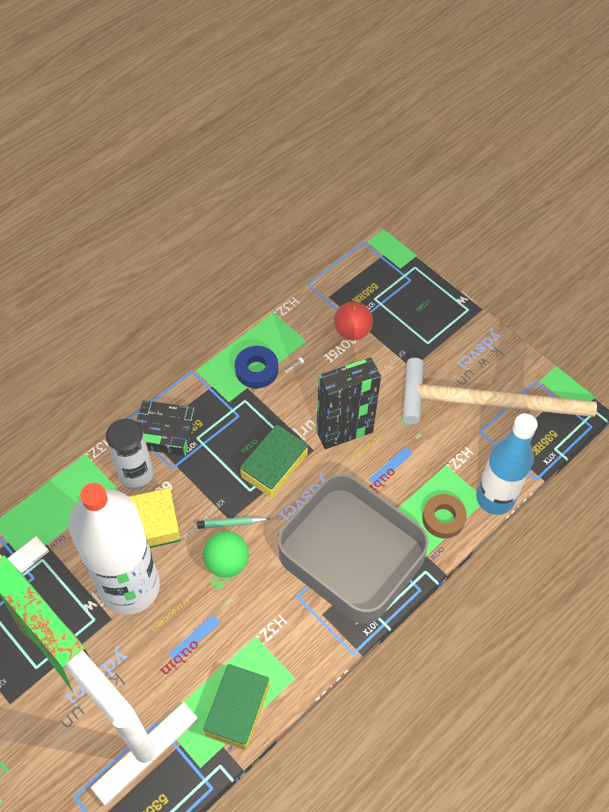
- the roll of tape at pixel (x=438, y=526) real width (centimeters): 6
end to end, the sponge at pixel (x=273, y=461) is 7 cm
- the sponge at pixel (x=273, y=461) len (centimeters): 7
